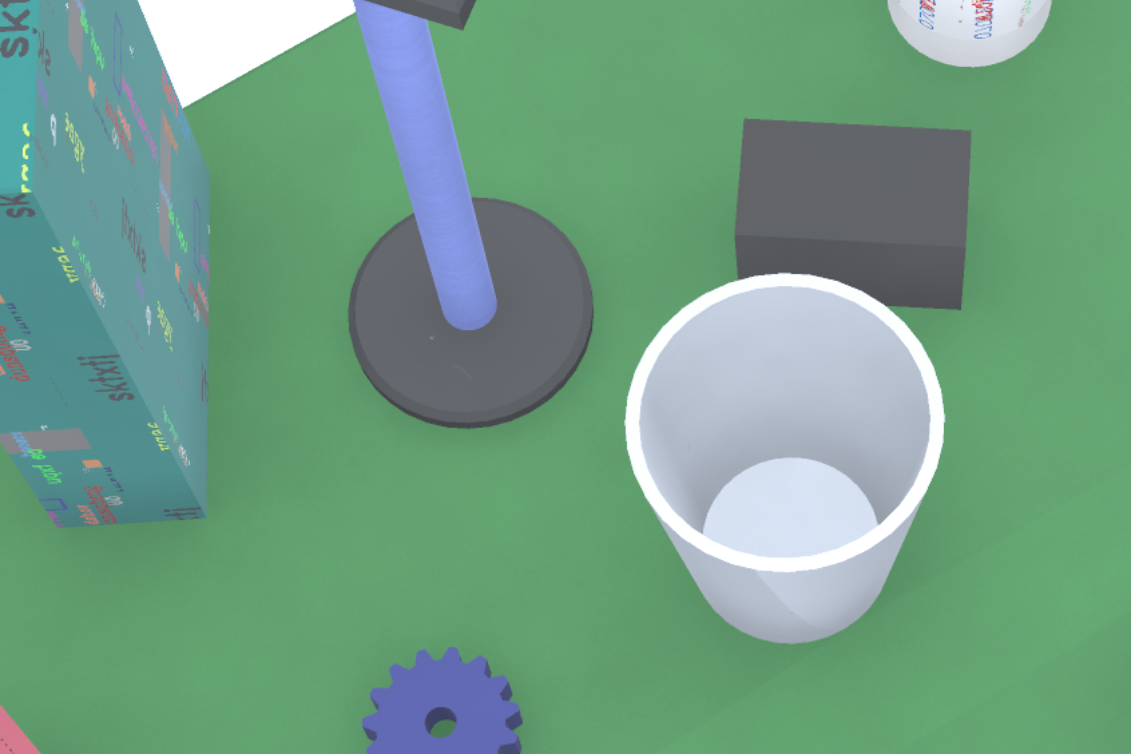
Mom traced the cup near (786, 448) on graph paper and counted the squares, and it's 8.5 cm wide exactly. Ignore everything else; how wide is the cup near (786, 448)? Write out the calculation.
Real size = 8.5 cm (given)
No estimate is needed, so the answer is 8.5 cm.
